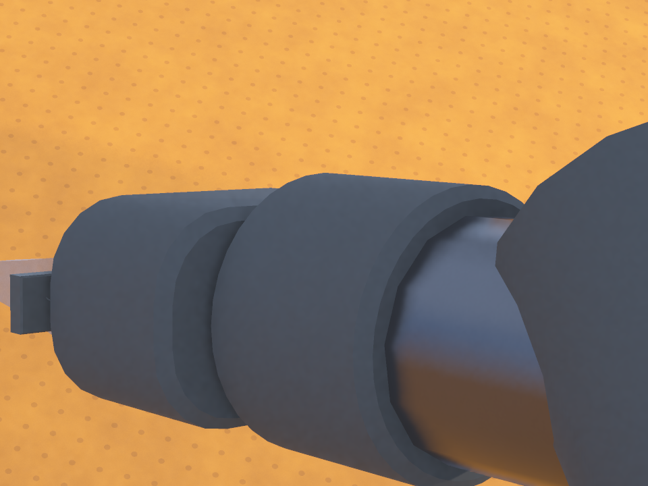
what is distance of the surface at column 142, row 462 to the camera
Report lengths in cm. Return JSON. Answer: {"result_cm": 154.2}
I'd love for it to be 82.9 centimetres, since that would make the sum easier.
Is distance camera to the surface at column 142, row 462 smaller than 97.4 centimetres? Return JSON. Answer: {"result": false}
